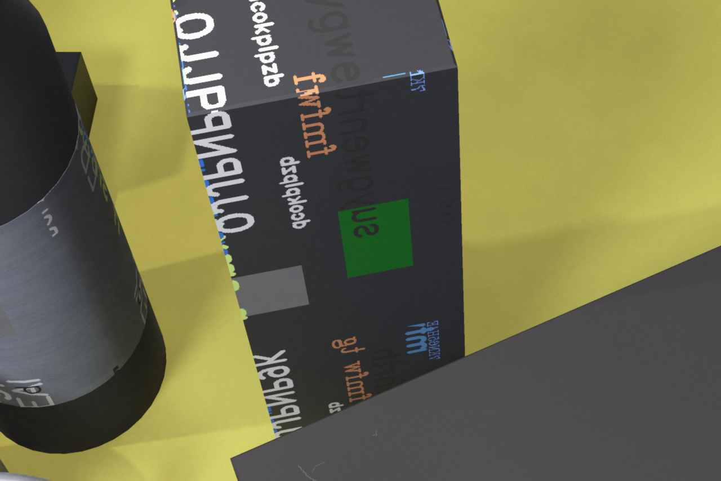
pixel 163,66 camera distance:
66.6 cm
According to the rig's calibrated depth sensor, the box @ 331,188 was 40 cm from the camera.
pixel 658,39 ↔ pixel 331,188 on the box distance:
27 cm
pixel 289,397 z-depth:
49.5 cm
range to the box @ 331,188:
40 cm
